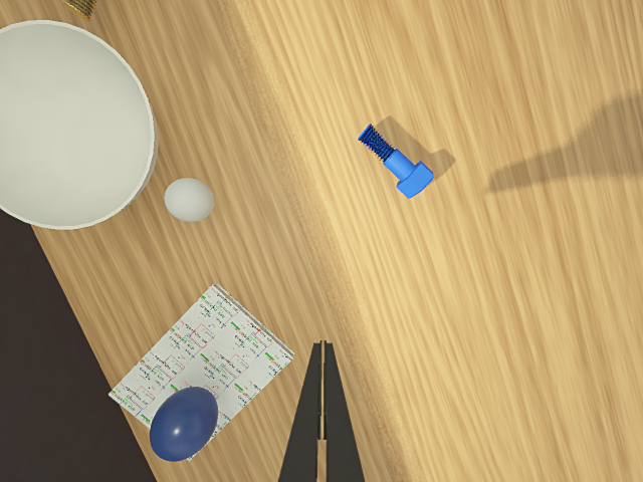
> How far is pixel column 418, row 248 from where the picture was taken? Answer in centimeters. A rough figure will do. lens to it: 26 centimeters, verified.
26 centimeters.
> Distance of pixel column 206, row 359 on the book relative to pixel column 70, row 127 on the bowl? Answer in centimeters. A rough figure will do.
Approx. 28 centimeters.
